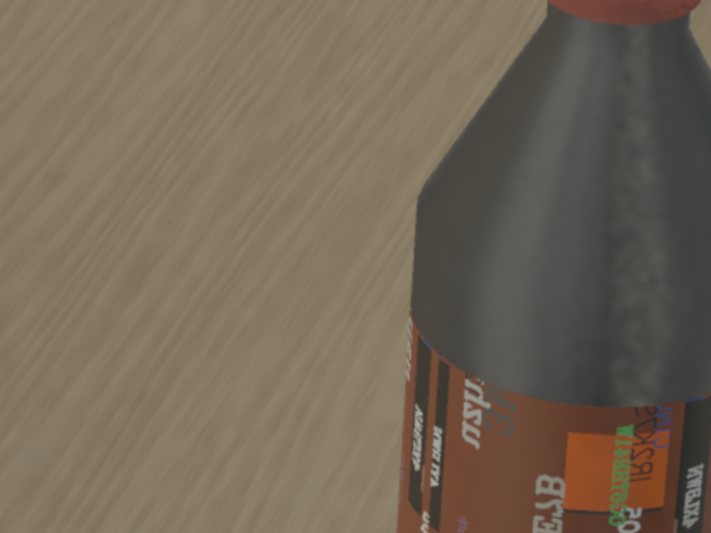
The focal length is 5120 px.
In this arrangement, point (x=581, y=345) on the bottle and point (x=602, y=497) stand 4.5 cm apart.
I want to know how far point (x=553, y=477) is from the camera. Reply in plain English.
Depth: 129.5 cm.
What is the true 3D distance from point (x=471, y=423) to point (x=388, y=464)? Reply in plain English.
It comes to 220 cm.
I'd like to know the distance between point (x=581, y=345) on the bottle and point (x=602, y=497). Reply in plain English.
According to the information above, 4.5 cm.
